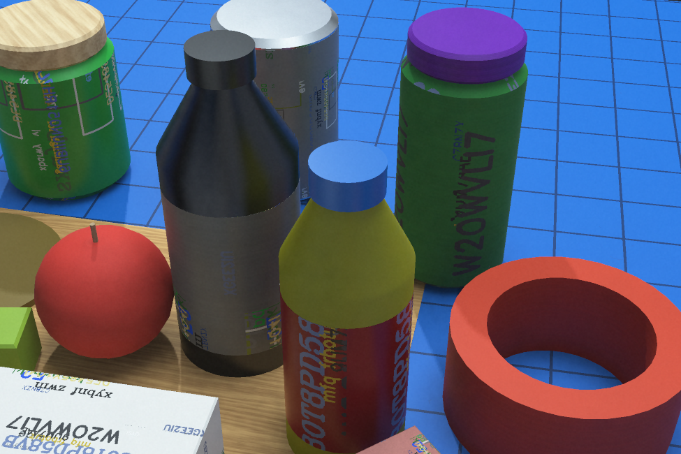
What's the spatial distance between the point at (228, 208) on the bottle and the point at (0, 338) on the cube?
Approx. 13.4 cm
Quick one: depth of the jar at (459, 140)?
Approx. 47.8 cm
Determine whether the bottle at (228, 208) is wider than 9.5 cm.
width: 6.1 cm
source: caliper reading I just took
No
